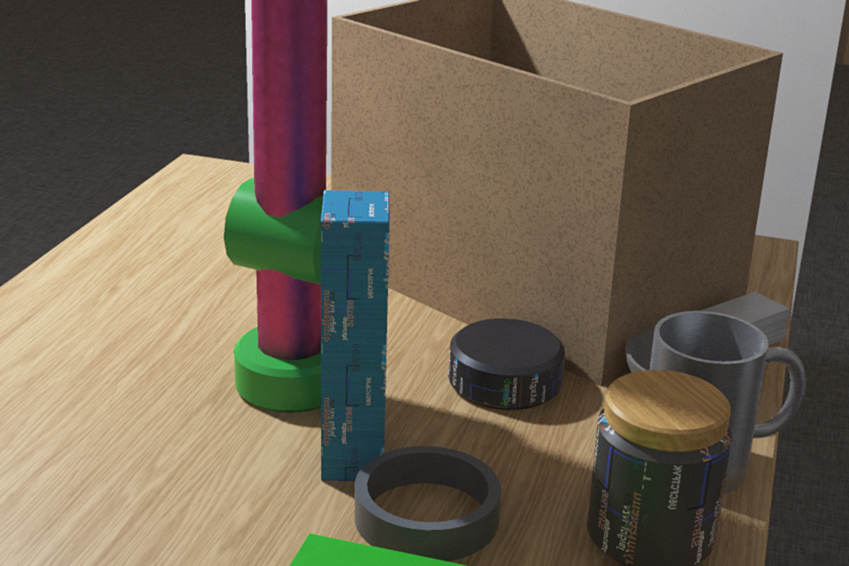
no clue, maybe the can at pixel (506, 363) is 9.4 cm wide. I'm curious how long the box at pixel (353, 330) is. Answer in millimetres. About 189 mm.
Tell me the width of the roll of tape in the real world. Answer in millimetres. About 91 mm.
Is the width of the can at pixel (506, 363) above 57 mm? Yes.
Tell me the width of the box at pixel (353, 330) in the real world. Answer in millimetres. About 41 mm.
